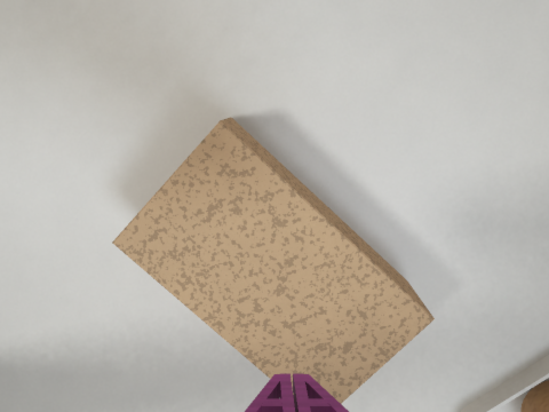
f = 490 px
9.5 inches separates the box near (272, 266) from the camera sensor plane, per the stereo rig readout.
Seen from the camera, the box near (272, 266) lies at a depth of 9.5 inches.
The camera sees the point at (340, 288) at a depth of 9.6 inches.
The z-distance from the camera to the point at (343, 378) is 10 inches.
